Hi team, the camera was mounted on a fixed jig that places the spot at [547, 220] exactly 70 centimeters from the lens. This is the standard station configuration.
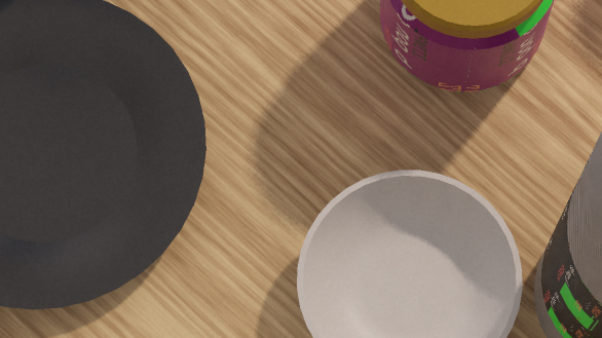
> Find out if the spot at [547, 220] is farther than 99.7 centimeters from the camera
no
